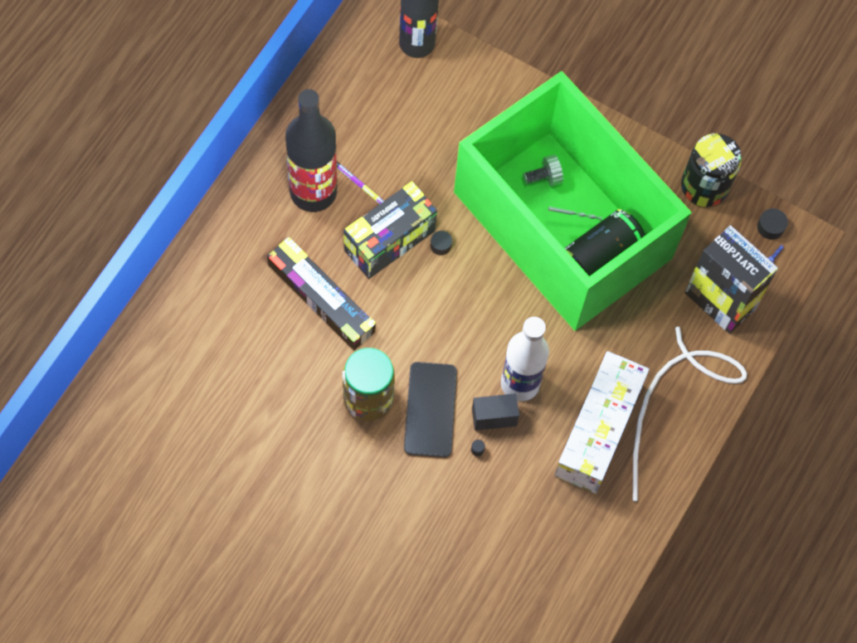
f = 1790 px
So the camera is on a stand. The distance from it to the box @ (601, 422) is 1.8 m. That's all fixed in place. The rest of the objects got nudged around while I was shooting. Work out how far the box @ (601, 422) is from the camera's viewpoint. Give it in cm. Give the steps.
Depth = 180.0 cm (from the question)
No estimate is needed, so the answer is 180.0 cm.
